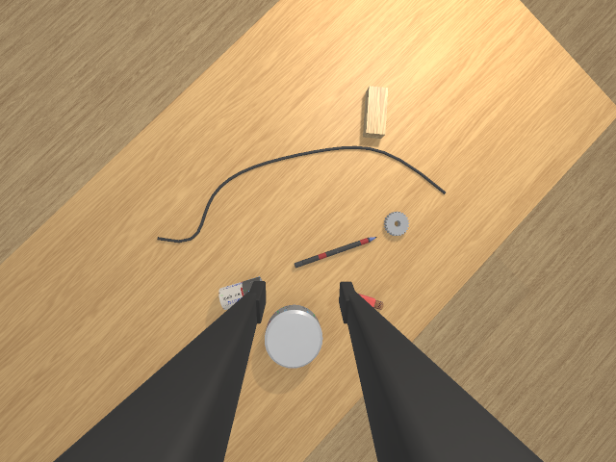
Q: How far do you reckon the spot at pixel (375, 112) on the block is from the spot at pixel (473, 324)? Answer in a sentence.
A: As the crow flies, the spot at pixel (375, 112) on the block to the spot at pixel (473, 324) is 1.459 m.
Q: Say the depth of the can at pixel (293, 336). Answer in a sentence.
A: Seen from the camera, the can at pixel (293, 336) lies at a depth of 0.373 m.
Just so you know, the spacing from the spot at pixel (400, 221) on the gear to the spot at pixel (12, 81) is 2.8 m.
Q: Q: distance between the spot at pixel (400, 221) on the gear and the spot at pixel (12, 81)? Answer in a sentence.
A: From the spot at pixel (400, 221) on the gear to the spot at pixel (12, 81) it is 2.8 m.
